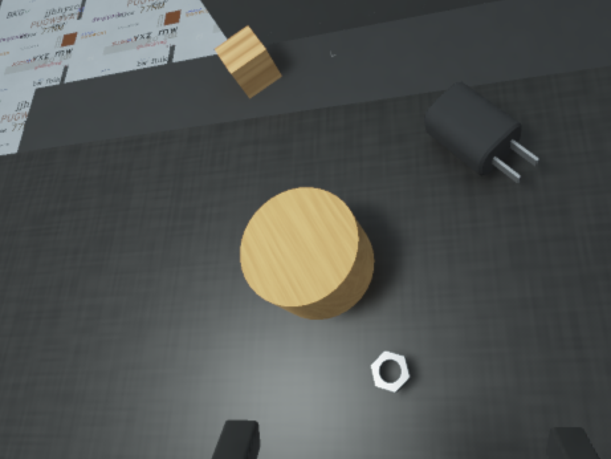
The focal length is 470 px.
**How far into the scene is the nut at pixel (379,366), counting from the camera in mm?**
222 mm

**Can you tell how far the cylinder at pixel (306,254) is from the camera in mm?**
224 mm

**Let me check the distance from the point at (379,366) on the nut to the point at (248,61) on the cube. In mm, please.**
193 mm

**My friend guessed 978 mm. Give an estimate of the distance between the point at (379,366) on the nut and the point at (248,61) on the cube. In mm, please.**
193 mm

